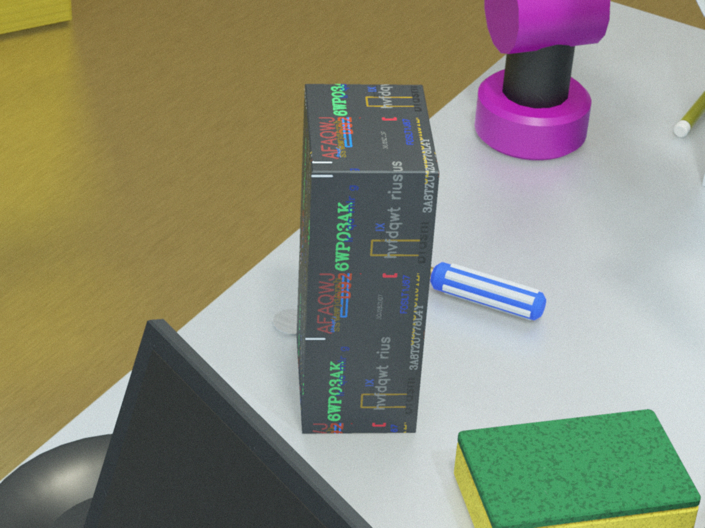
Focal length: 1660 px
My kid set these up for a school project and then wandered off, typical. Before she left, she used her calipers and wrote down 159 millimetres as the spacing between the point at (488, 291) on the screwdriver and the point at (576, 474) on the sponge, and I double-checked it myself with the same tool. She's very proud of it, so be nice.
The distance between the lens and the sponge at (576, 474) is 758 millimetres.
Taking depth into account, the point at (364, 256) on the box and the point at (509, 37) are 280 millimetres apart.
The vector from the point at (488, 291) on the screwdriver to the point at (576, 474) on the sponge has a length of 159 millimetres.
